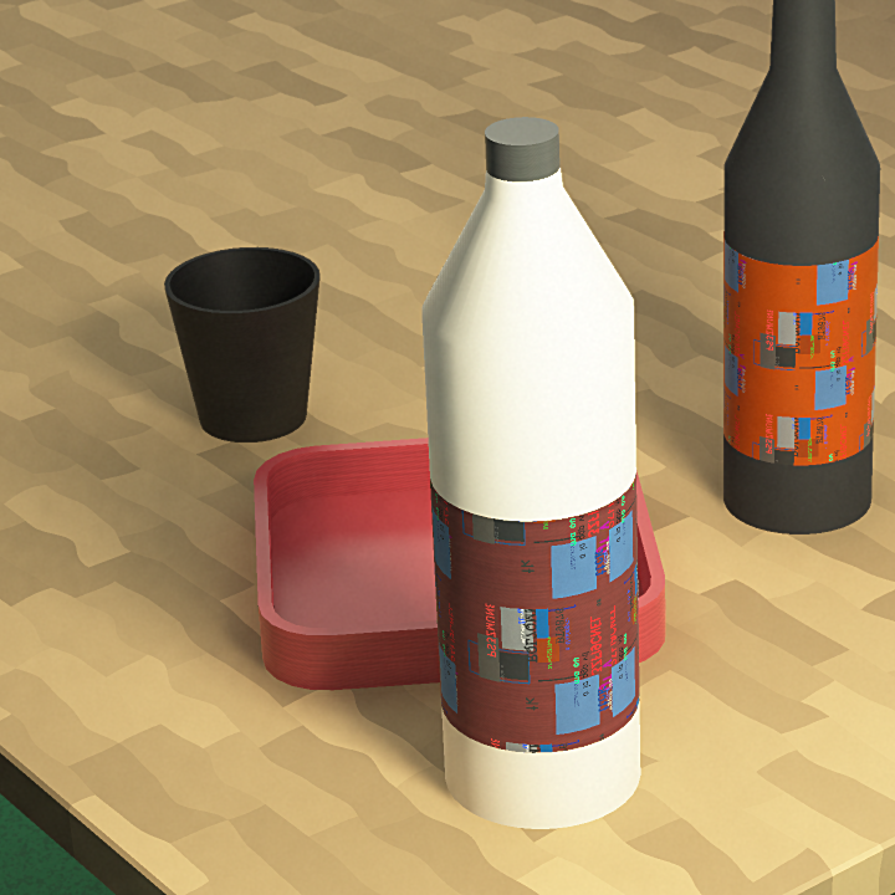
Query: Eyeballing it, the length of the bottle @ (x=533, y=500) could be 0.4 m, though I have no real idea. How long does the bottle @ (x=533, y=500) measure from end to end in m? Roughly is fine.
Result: 0.3 m or so.
